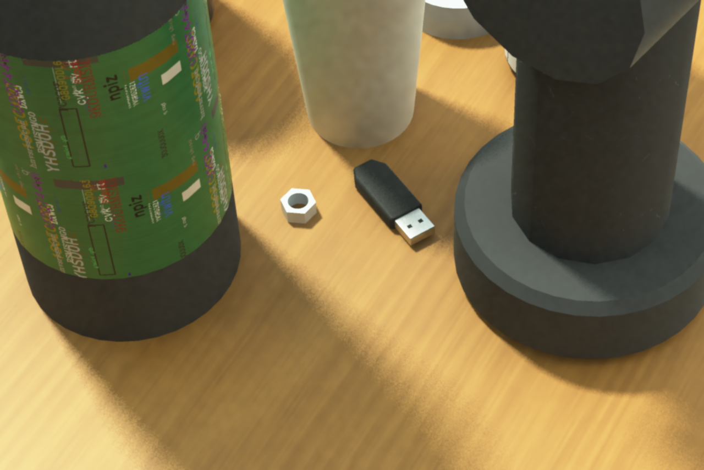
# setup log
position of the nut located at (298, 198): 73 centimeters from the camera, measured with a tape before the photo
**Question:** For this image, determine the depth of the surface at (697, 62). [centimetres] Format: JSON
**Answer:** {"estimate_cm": 77.4}

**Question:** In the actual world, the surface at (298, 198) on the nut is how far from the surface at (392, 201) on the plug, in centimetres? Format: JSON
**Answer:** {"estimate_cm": 4}

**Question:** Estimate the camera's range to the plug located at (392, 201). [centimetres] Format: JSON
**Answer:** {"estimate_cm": 72.1}

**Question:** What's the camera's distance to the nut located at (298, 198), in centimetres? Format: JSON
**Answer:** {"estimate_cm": 73}

